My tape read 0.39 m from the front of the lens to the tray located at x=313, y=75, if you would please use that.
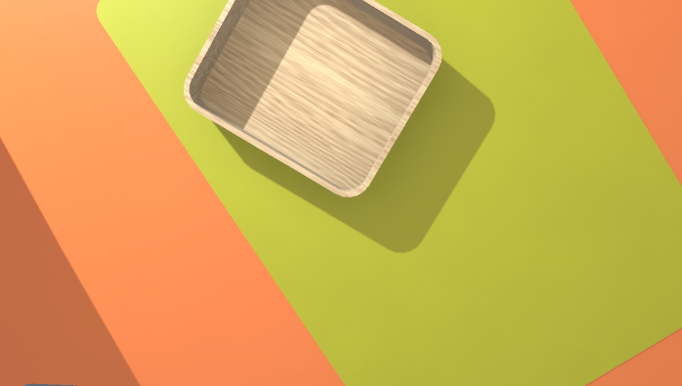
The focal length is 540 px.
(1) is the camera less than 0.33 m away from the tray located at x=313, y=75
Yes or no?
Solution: No.
